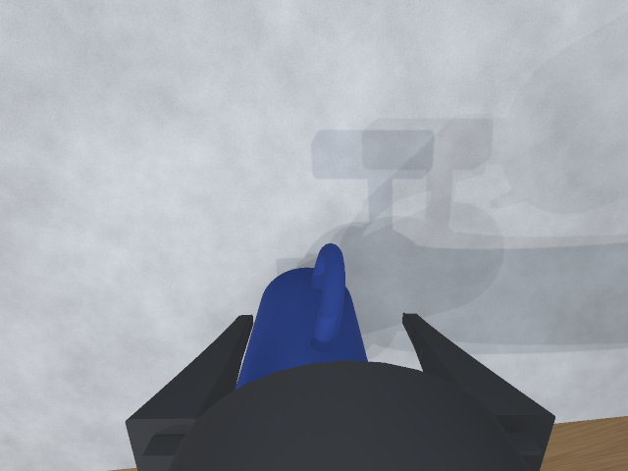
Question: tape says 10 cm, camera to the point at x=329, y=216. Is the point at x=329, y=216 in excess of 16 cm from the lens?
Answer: no

